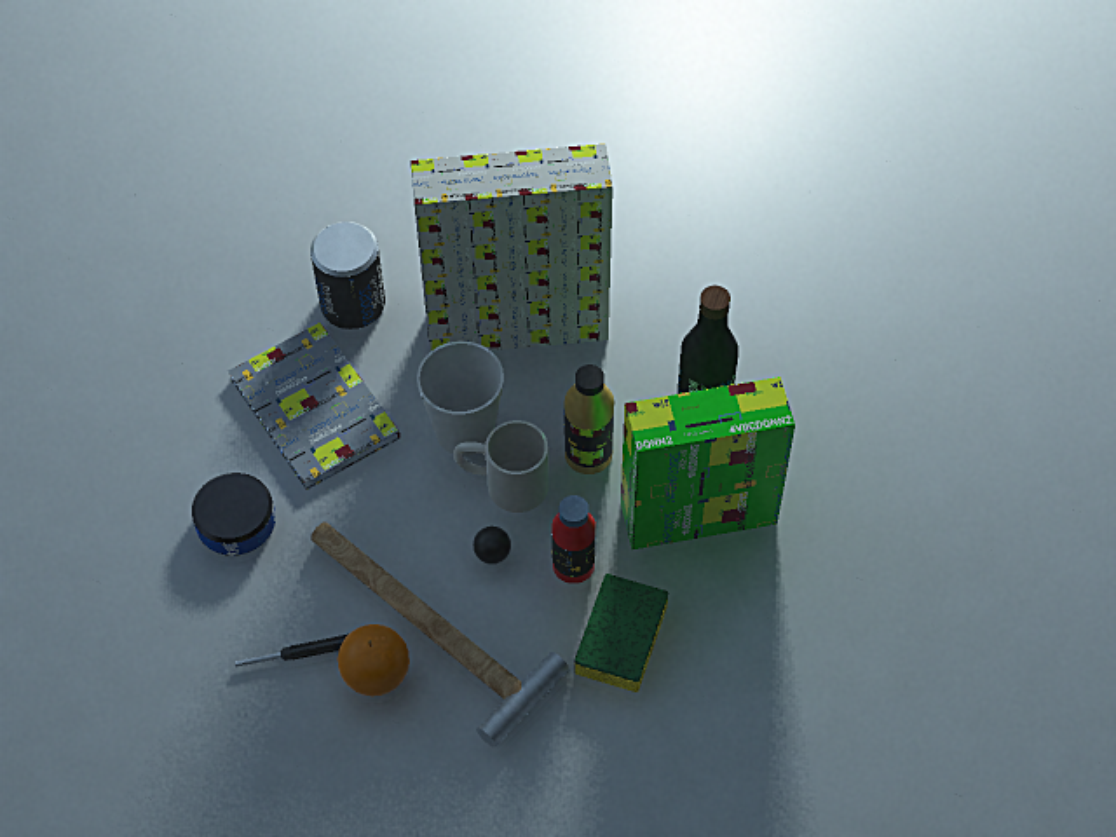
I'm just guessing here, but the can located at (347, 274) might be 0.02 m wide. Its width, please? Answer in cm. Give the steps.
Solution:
Depth ~ 219.0 cm
Edges: (316, 280), (380, 270)
Size in the image = sqrt((380 - 316)**2 + (280 - 270)**2) = 65 px
Focal length ~ 2010 px
True size = depth * size in the image / focal length = 219.0 * 65 / 2010 = 7.1 cm
